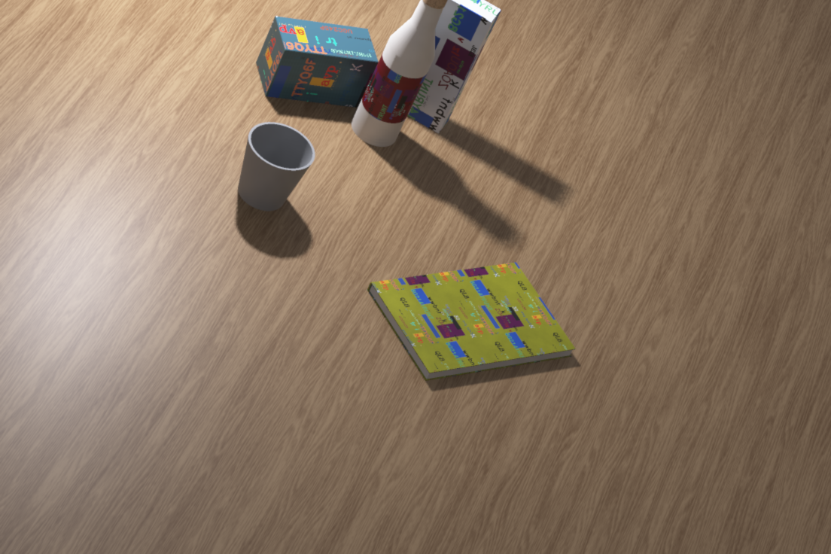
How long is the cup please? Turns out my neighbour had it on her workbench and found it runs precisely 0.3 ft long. 0.3 ft
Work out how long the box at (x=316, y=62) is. around 0.4 ft
